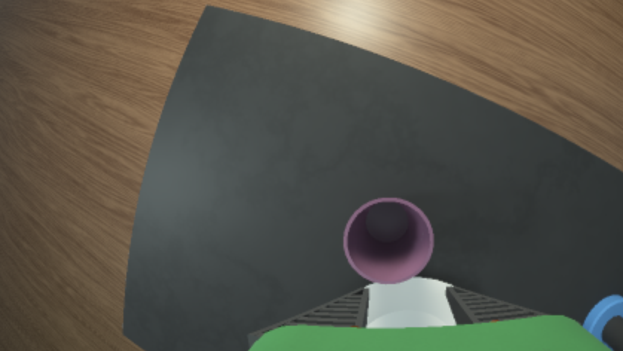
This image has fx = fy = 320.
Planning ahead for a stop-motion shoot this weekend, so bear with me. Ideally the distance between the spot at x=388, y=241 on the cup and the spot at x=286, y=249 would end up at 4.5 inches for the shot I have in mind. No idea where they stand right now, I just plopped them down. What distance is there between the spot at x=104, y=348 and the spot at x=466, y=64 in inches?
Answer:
85.7
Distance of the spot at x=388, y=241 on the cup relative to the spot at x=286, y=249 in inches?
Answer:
4.6
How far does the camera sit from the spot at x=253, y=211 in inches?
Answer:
14.7
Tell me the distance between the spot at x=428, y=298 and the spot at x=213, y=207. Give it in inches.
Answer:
10.8
